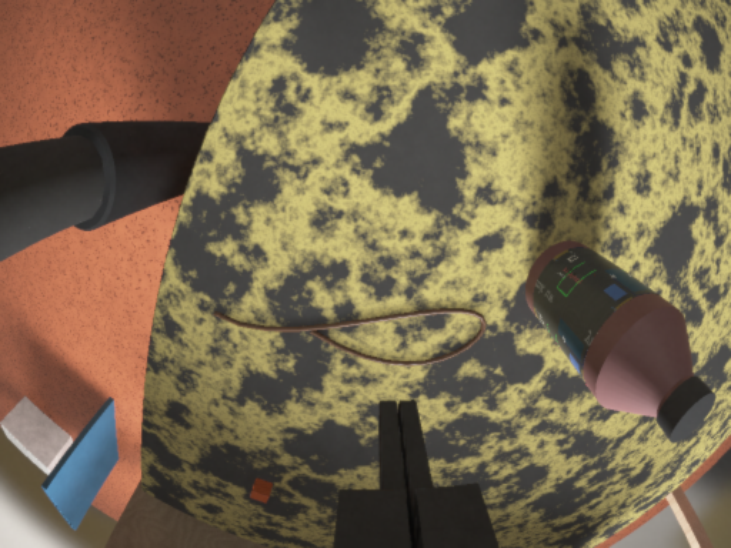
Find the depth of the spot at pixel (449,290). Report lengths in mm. Approximately 229mm.
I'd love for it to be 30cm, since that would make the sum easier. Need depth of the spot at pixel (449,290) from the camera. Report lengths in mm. It's about 229mm away.
